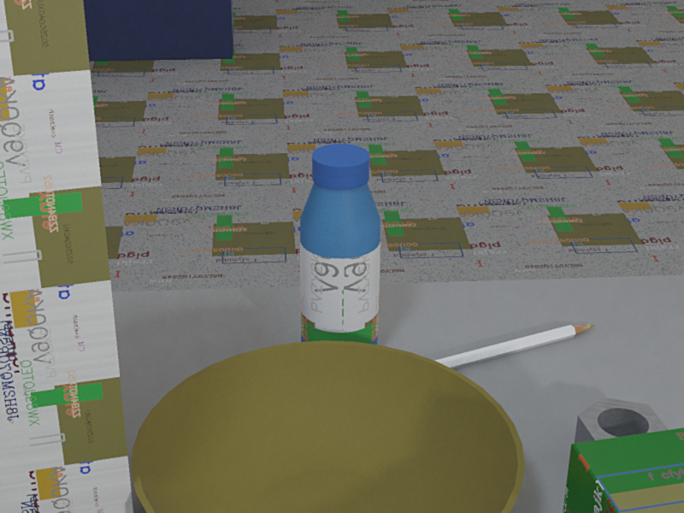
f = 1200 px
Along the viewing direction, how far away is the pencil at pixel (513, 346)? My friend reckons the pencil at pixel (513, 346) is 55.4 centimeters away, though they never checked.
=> approximately 67.6 centimeters
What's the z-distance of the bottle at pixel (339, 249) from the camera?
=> approximately 62.2 centimeters
